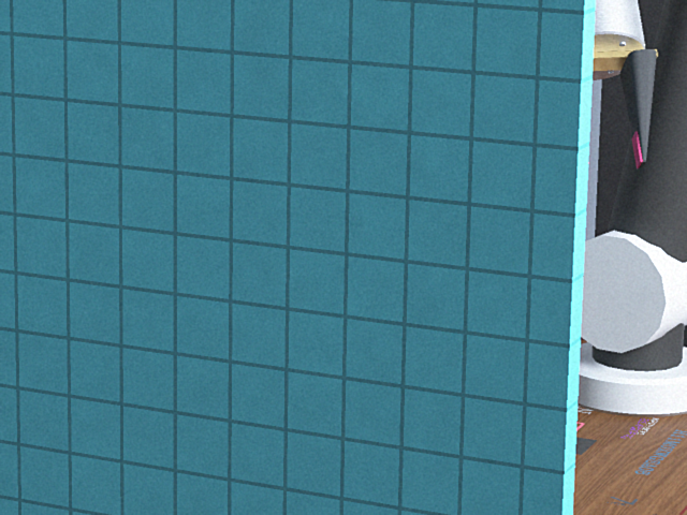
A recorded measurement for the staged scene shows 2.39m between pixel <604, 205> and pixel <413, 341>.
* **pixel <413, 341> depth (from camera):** 1.36m
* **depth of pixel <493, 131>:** 1.31m
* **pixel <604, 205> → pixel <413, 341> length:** 2.39m
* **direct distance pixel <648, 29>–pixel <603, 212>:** 0.32m
